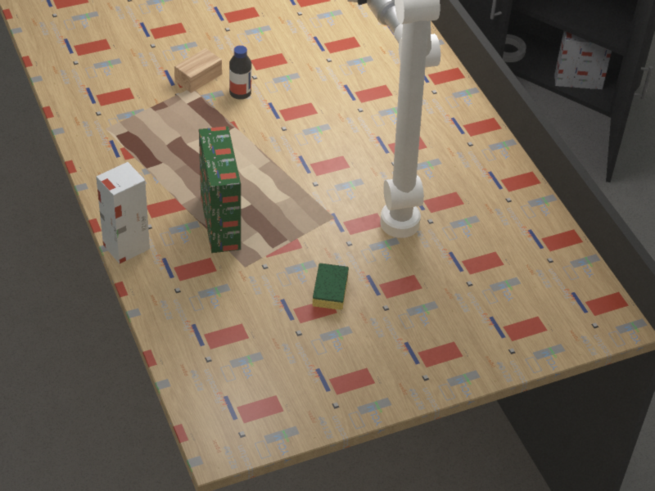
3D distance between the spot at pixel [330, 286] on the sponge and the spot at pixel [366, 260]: 0.13 m
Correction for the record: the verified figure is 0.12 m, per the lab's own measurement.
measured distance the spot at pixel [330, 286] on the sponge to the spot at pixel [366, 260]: 0.12 m
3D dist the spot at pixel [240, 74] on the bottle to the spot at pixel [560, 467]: 1.13 m
